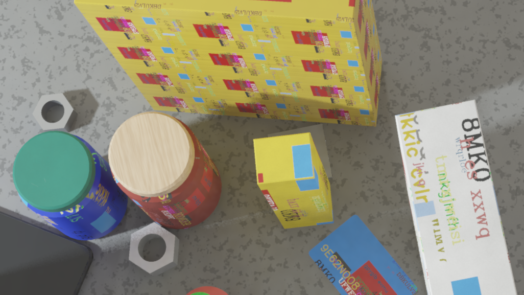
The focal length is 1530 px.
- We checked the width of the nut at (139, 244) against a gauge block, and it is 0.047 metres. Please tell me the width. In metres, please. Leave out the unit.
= 0.047
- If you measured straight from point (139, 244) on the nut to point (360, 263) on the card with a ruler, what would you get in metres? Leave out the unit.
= 0.19
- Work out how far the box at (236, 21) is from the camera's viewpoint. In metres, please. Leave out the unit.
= 1.086
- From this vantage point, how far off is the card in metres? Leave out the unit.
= 1.312
